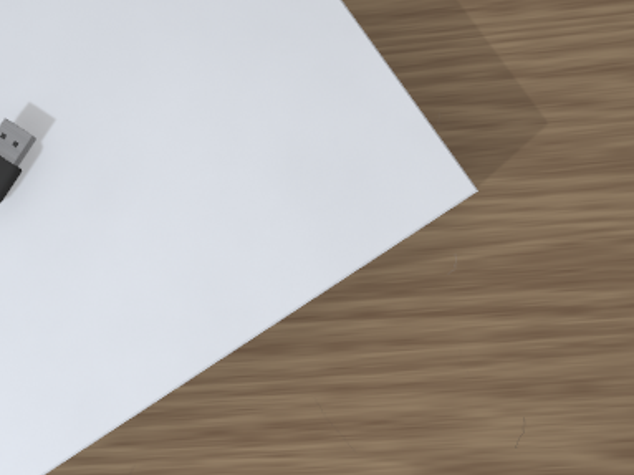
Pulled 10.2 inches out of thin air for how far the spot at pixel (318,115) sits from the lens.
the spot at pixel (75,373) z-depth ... 8.7 inches
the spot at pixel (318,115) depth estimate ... 9.2 inches
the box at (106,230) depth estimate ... 8.9 inches
